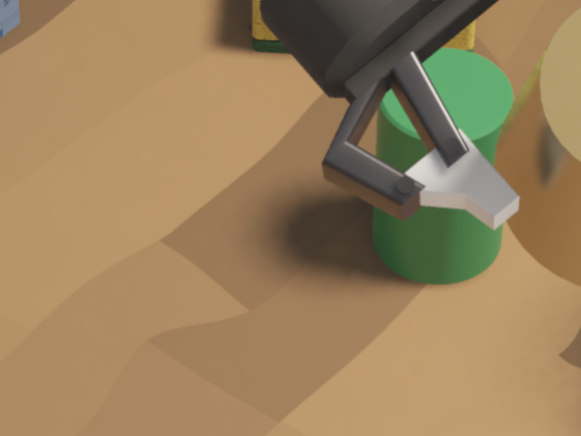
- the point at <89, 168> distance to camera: 4.2 feet
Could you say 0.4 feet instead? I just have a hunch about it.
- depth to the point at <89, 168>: 4.2 feet
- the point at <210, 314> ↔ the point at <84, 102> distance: 0.4 feet
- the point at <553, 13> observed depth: 4.4 feet
